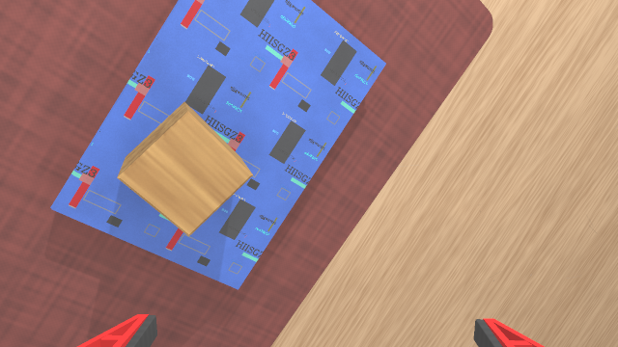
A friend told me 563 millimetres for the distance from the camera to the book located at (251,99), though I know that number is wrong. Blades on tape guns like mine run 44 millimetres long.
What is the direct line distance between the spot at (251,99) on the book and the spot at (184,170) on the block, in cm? 7.9
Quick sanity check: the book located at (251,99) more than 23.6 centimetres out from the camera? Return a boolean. true
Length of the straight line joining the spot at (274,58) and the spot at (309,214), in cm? 13.6
